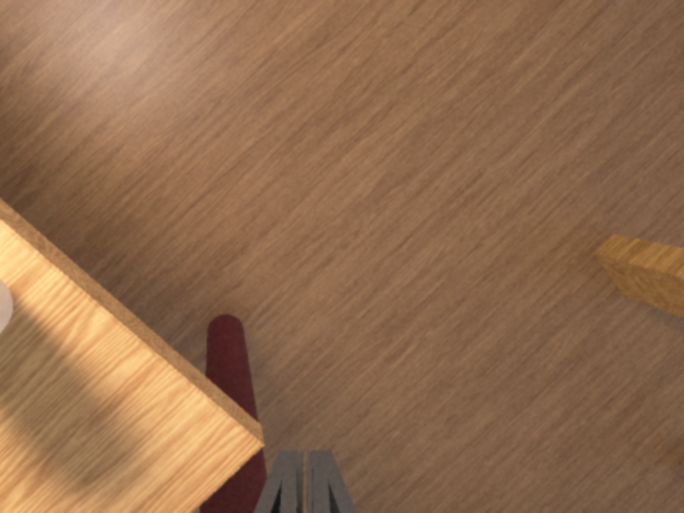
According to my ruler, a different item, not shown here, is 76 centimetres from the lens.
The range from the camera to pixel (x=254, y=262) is 119 centimetres.
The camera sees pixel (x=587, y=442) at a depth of 158 centimetres.
